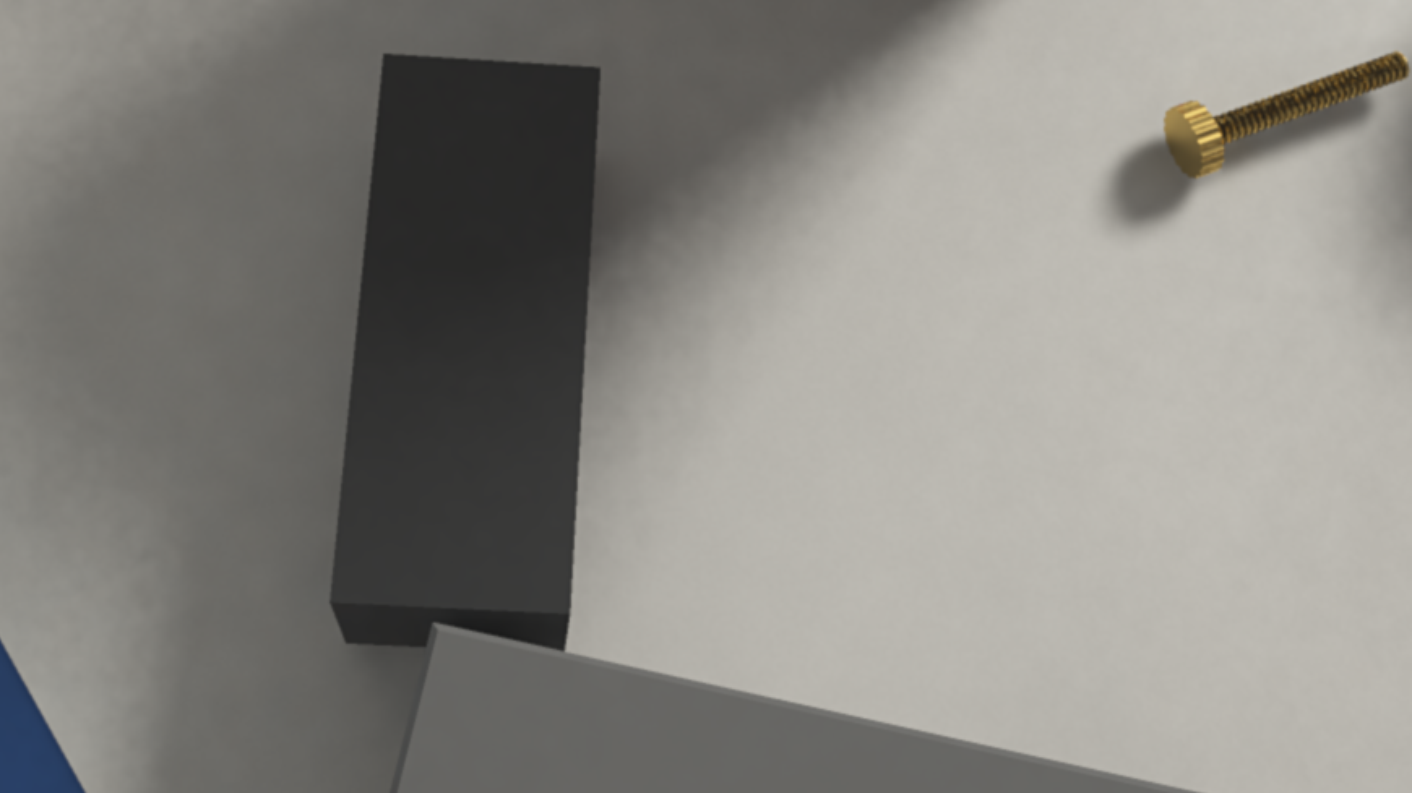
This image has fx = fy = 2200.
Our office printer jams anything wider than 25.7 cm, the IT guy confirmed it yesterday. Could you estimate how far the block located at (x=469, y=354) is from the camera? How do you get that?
True span ≈ 6.4 cm
Edge pixels: (449, 624), (480, 61)
Span in the image = √((480 - 449)² + (624 - 61)²) = 564 px
Distance from the camera = focal length · true span / span in the image = 2200 · 6.4 / 564 = 25.0 cm
